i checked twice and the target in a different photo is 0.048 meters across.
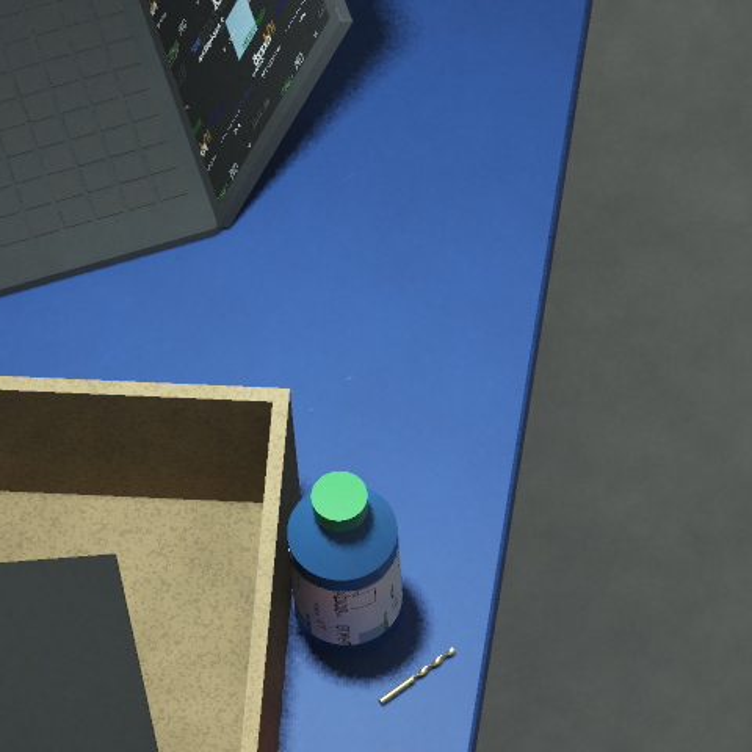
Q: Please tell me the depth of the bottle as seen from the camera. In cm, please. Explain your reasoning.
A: True span: about 5.9 cm
Opposite edges: (290, 569), (398, 558)
Span in pixels = sqrt((398 - 290)^2 + (569 - 558)^2) = 109 px
Focal length: about 5420 px
Distance = focal length * true span / span in pixels = 5420 * 5.9 / 109 = 293.4 cm
